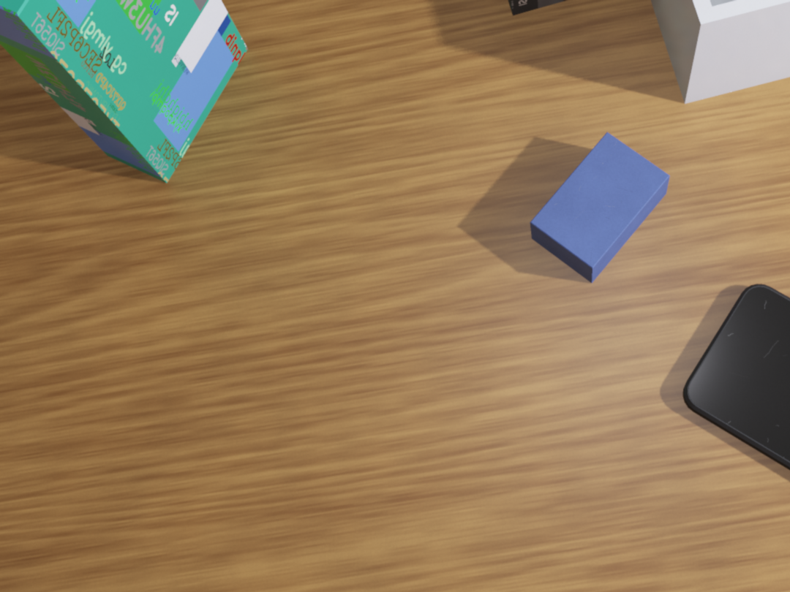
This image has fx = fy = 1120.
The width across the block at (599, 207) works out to 4 centimeters.
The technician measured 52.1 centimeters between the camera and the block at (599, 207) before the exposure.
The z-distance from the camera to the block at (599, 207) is 52.1 centimeters.
